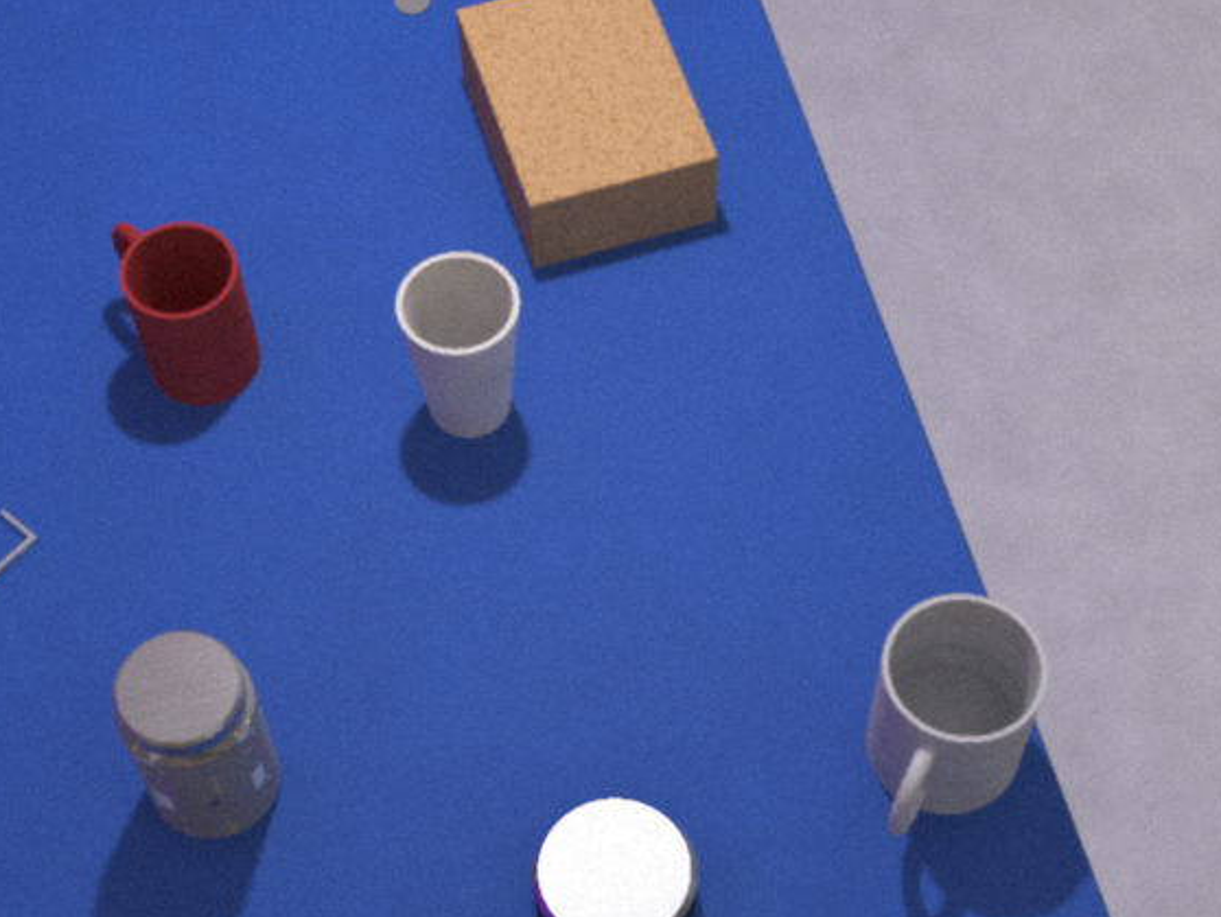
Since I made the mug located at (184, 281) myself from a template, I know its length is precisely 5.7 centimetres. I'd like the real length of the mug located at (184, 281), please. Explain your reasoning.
True size = 5.7 cm (your figure)
So the length is 5.7 cm.
